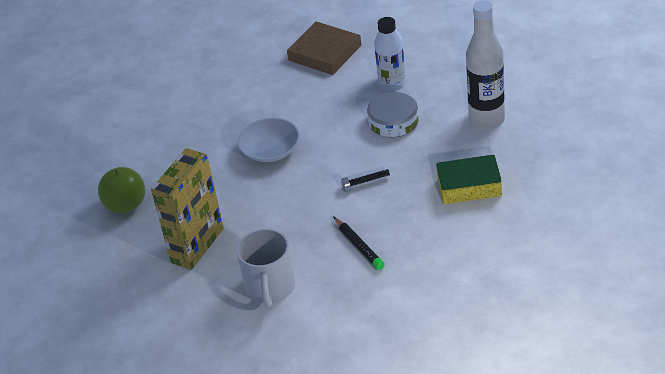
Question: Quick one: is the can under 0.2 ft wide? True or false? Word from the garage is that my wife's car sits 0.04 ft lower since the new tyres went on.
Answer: false

